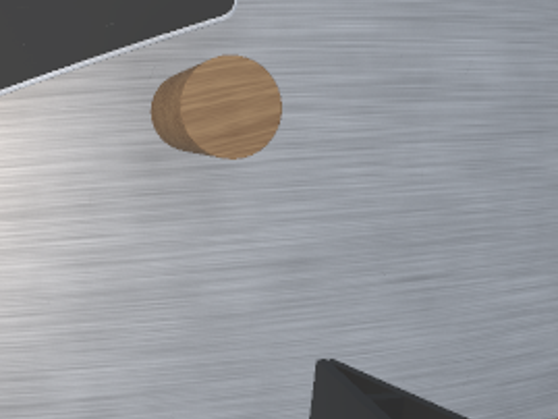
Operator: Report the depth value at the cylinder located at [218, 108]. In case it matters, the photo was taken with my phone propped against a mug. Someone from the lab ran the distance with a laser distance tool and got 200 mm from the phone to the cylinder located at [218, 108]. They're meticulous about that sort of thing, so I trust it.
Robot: Using the given value, 200 mm.
